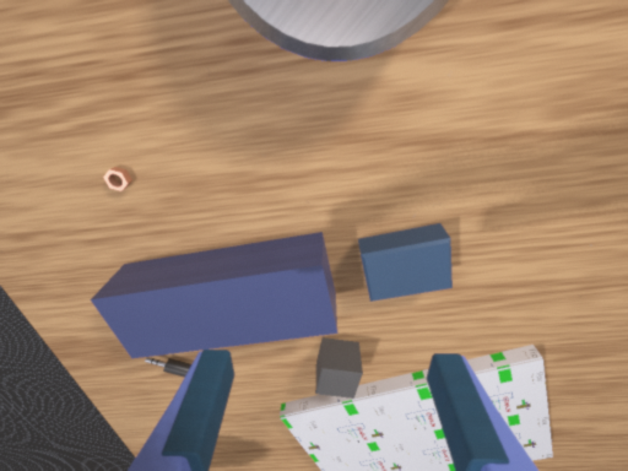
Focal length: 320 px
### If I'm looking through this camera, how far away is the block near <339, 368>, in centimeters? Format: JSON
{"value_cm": 19}

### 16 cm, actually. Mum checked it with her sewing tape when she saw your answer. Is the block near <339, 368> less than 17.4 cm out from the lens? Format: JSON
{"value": true}

